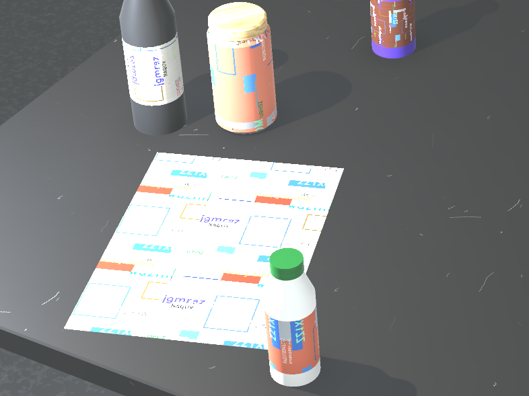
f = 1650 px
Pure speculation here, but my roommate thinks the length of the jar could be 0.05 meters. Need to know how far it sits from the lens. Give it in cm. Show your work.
Actual size ~ 14.6 cm
Edges: (236, 3), (246, 133)
Size in the image = sqrt((246 - 236)**2 + (133 - 3)**2) = 130 px
Distance from the camera = focal length * actual size / size in the image = 1650 * 14.6 / 130 = 185.3 cm
